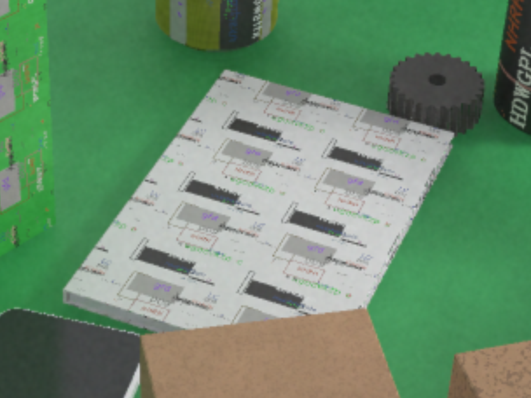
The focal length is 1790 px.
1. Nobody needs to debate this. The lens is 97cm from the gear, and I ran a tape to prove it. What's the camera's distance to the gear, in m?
You said it's 0.97 meters.
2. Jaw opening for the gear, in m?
0.053 meters
